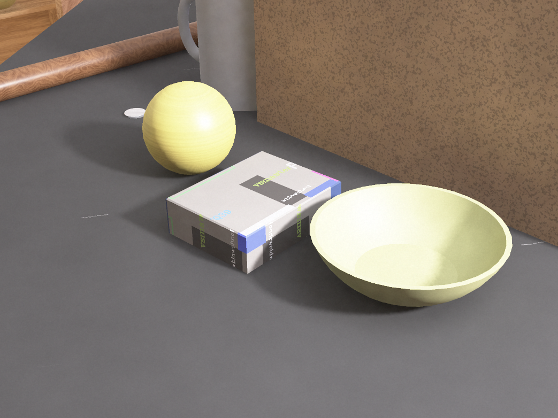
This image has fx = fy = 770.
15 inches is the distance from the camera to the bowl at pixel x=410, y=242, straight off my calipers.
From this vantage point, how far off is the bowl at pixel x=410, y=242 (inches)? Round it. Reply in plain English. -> The bowl at pixel x=410, y=242 is at a depth of 15 inches.
